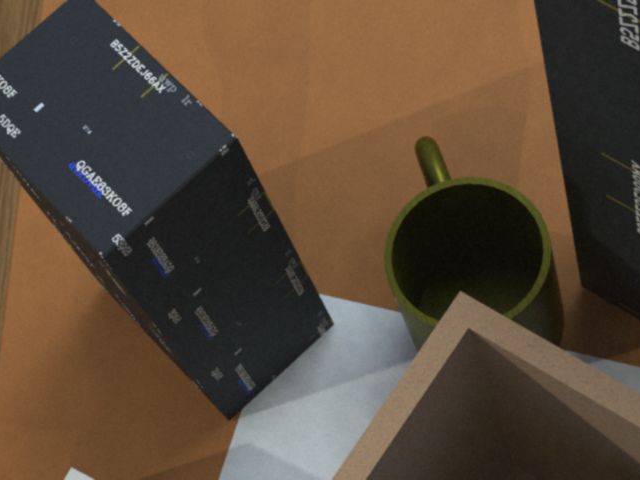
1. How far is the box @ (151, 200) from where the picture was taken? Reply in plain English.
About 65 centimeters from the camera.
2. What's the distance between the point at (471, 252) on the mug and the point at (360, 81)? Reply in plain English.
Somewhere around 10.6 centimeters.
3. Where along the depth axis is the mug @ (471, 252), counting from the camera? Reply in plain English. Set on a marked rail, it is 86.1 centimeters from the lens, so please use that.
It's 86.1 centimeters away.
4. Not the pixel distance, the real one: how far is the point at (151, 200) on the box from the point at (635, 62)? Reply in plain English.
It comes to 18.7 centimeters.
